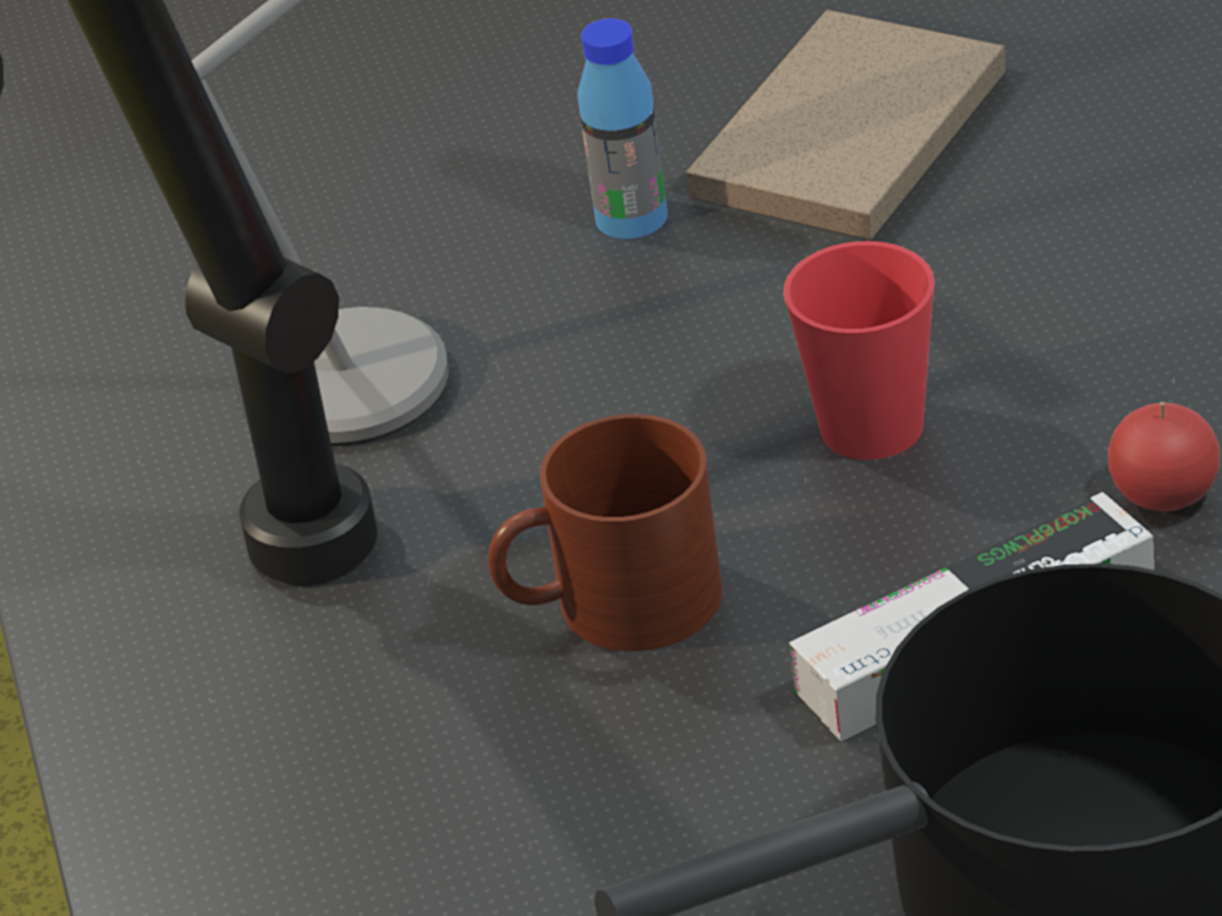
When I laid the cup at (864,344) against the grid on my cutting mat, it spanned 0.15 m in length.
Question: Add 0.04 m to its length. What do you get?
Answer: 0.19 m

